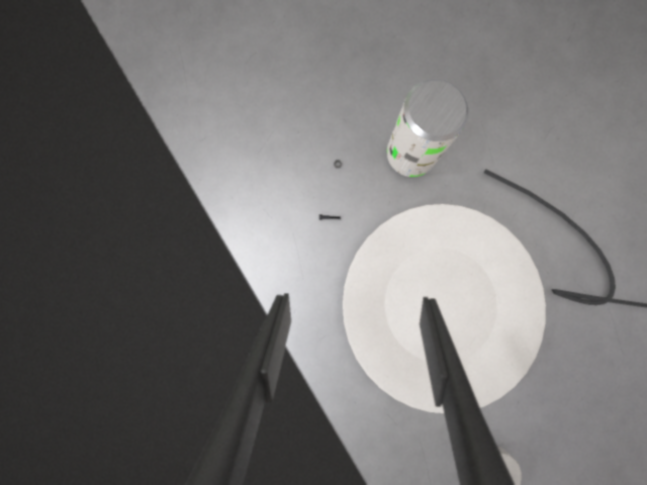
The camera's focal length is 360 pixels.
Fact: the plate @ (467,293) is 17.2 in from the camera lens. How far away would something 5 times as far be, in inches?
That would be 86 in.
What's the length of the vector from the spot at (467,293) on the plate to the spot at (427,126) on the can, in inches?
8.5 in
